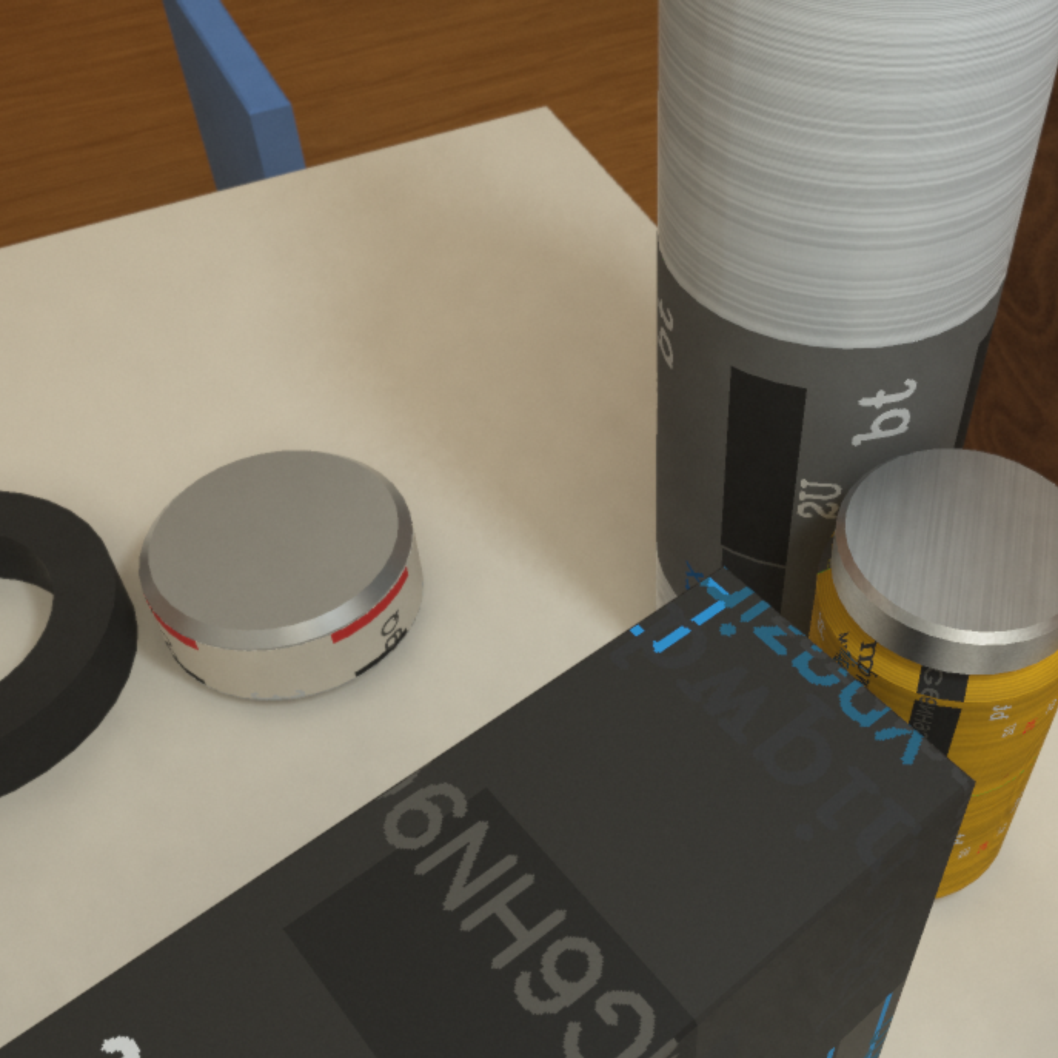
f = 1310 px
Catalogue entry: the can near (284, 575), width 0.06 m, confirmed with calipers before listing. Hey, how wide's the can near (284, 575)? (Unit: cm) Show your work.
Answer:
Real size ≈ 6.0 cm (from the question)
So the width is 6.0 cm.
